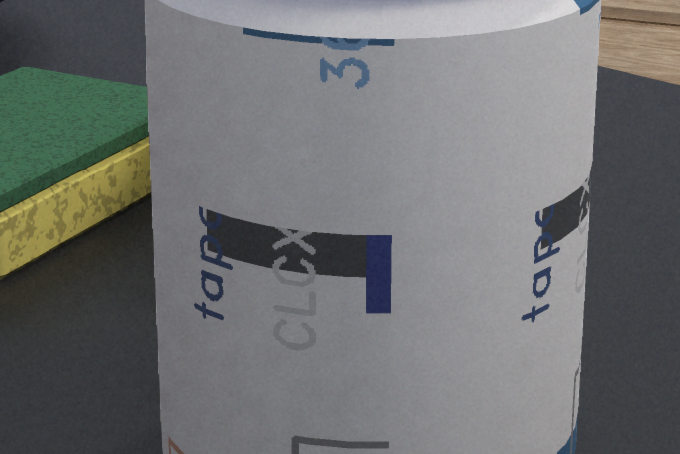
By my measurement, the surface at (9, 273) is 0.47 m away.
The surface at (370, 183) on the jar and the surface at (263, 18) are 0.034 m apart.
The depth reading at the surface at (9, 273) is 0.47 m.
